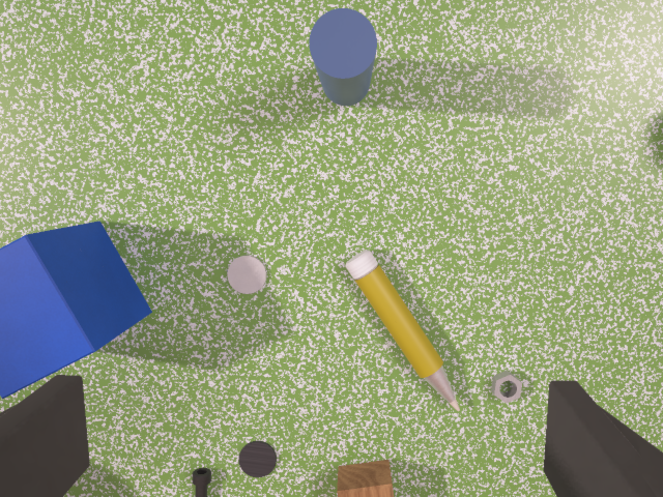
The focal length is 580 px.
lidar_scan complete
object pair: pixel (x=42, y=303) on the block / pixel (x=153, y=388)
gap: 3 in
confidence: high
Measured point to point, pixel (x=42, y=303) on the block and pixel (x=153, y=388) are 3 in apart.
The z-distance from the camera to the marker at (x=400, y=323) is 9 in.
